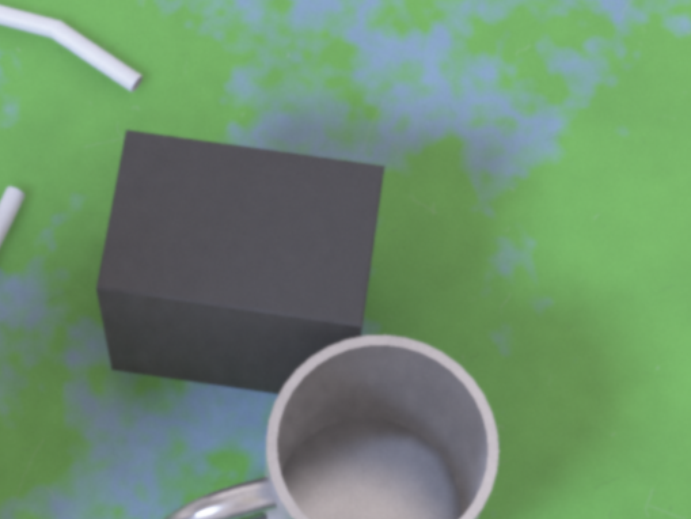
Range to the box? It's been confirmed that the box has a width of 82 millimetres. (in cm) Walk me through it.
Physical span = 8.2 cm (as stated)
Opposite edges: (103, 247), (366, 285)
Apparent span = √((366 − 103)² + (285 − 247)²) = 266 px
Focal length ≈ 2090 px
Distance = focal length × physical span / apparent span = 2090 × 8.2 / 266 = 64.4 cm
